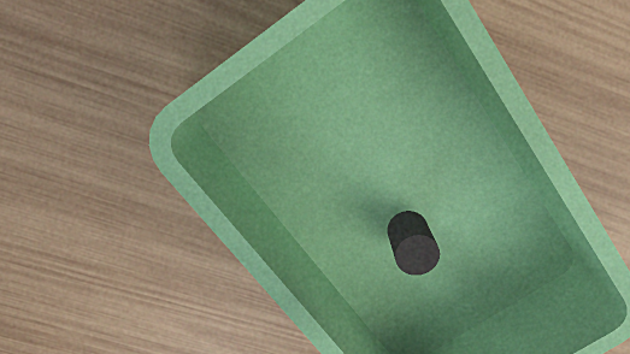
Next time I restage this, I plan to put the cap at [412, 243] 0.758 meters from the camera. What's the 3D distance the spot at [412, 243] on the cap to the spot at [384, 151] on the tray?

Approximately 0.034 meters

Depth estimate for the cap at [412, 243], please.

Approximately 0.173 meters

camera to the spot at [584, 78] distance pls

Approximately 0.177 meters

